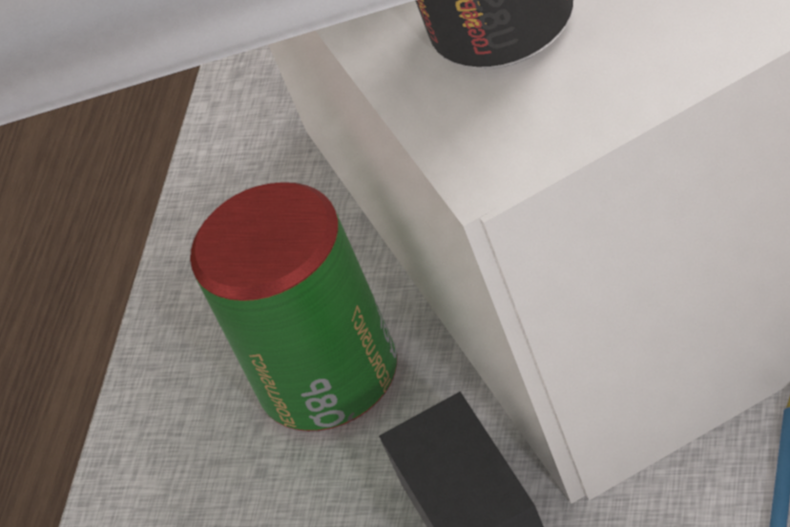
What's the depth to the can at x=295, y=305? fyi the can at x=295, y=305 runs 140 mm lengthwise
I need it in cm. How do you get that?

True size ≈ 14.0 cm (from the question)
Edge pixels: (239, 192), (353, 419)
Apparent size = √((353 - 239)² + (419 - 192)²) = 254 px
Focal length ≈ 2430 px
Depth = focal length · true size / apparent size = 2430 · 14.0 / 254 = 133.9 cm
